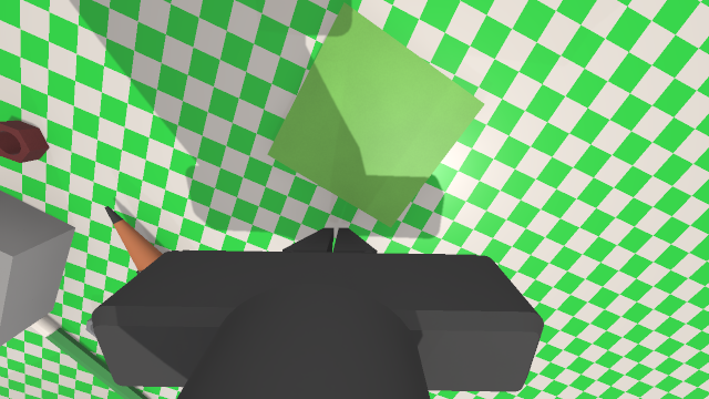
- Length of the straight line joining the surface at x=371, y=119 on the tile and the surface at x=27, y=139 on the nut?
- 18.6cm
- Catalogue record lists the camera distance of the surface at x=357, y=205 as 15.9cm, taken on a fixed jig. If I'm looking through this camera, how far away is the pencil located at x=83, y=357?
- 21.2cm
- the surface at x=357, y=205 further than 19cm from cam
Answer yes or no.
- No
